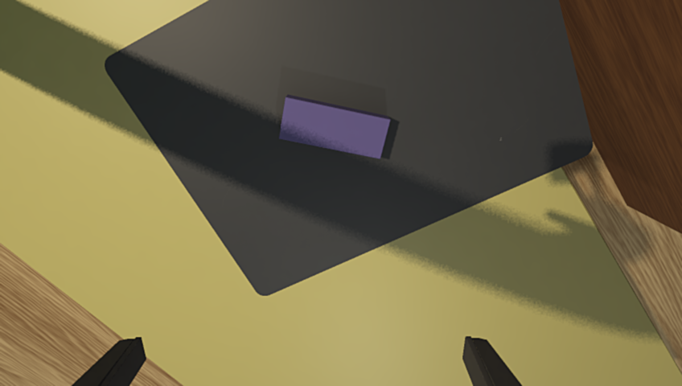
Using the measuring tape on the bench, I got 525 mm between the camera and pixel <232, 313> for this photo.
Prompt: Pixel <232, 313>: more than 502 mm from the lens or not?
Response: yes

